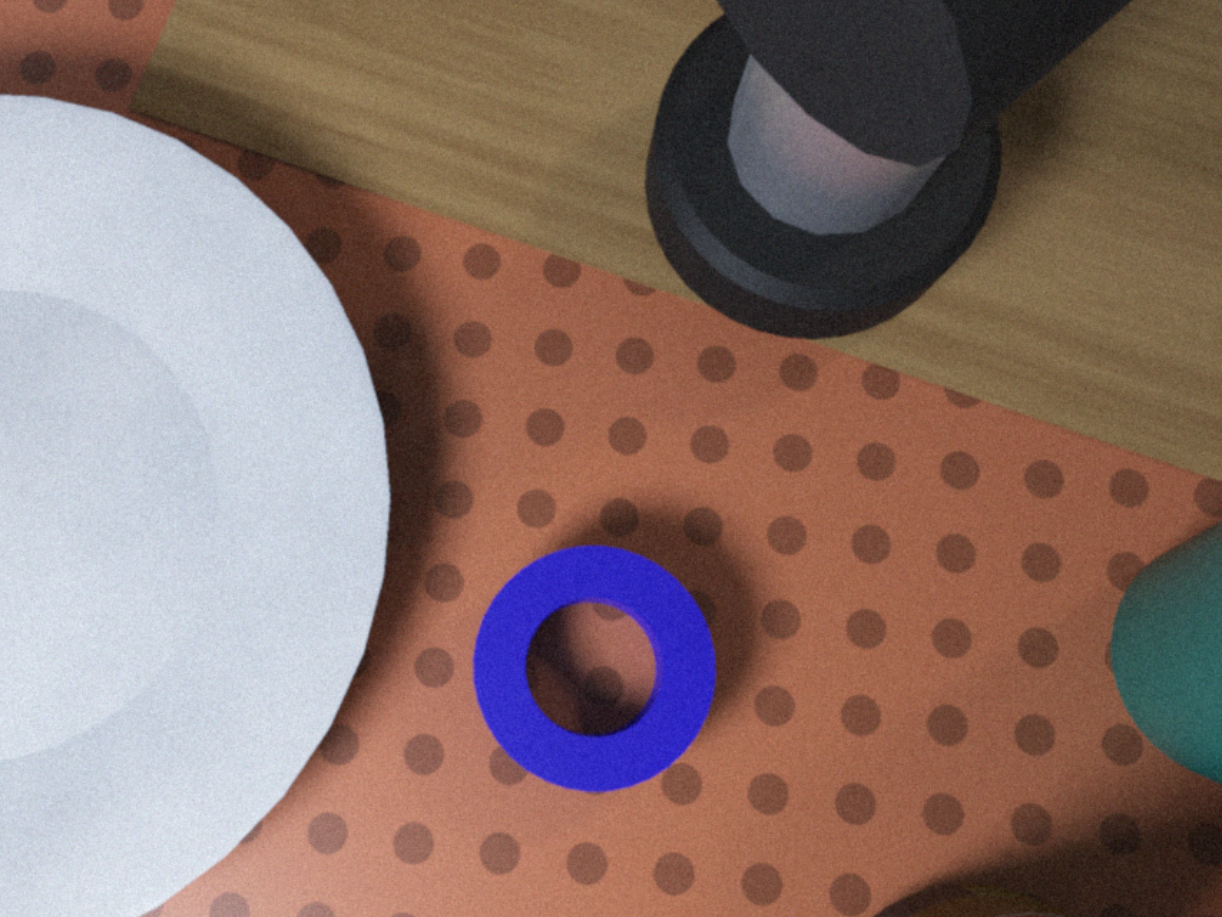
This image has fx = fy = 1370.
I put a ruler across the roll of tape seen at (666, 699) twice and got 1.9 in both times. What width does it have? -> 1.9 in
